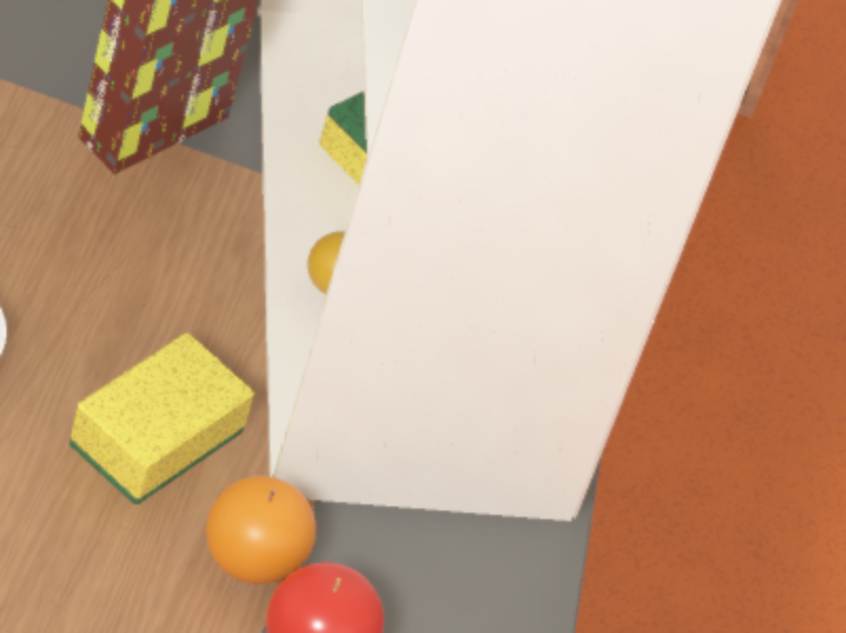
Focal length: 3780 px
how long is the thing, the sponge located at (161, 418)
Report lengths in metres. 0.1
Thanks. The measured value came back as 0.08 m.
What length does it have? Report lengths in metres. 0.08
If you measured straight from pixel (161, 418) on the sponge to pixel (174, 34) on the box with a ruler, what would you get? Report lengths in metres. 0.2
